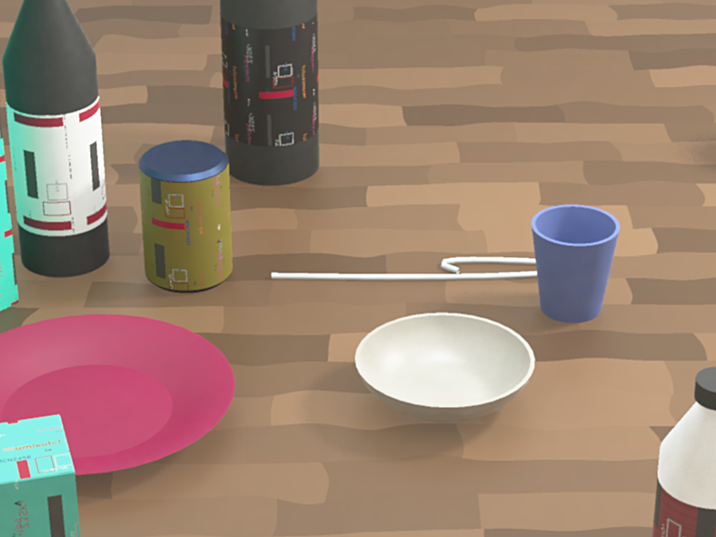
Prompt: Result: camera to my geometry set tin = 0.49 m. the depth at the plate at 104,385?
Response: 1.518 m

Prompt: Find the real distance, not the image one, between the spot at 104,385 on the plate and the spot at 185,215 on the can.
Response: 0.171 m

